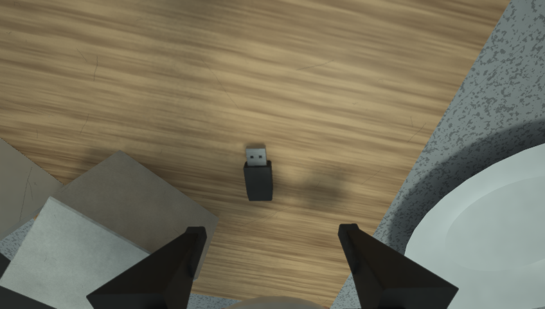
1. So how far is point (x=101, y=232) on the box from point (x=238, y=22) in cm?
12.4
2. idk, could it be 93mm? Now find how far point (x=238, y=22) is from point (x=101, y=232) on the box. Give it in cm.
12.4
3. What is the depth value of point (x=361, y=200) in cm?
15
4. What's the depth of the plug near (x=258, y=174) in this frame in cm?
13.3
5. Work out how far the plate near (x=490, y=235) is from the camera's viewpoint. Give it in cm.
15.7
